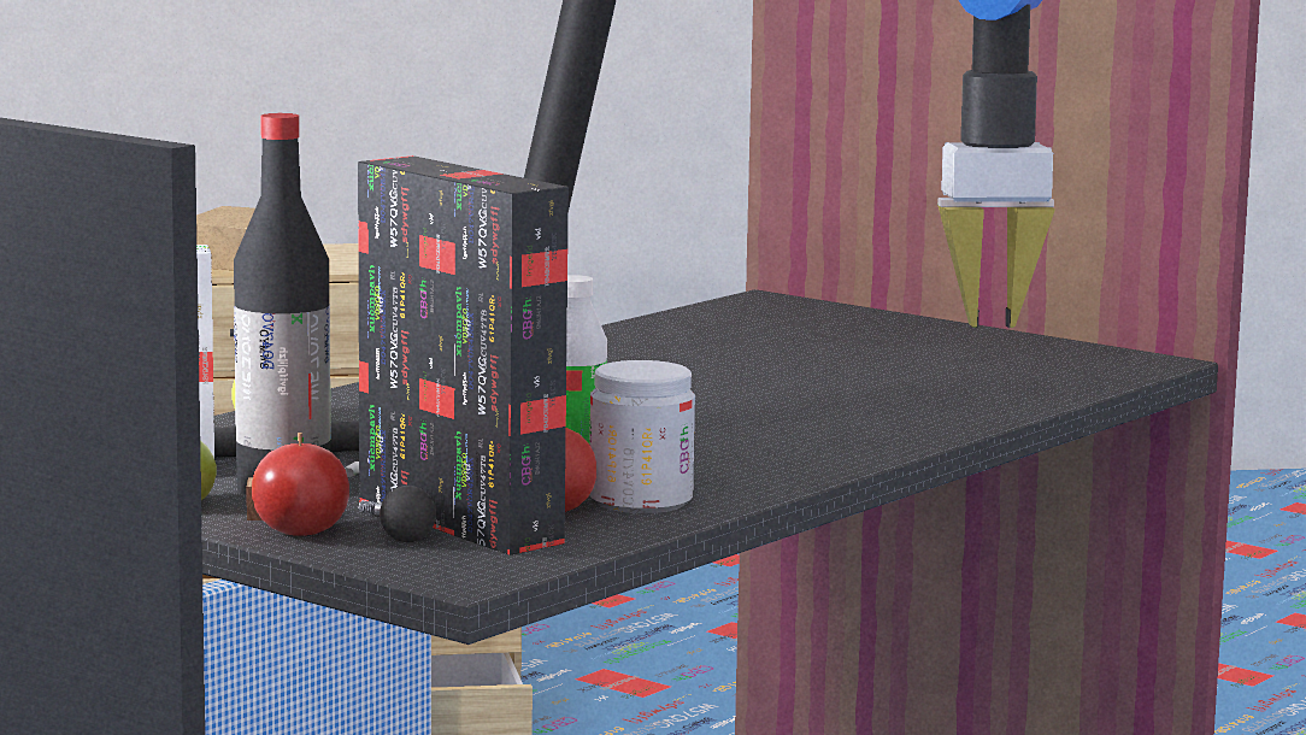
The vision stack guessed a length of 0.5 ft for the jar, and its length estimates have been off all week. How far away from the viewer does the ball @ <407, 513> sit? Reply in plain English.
The distance between the lens and the ball @ <407, 513> is 7.6 ft.
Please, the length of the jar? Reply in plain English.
The true length of the jar, not its pixel size, is 0.4 ft.
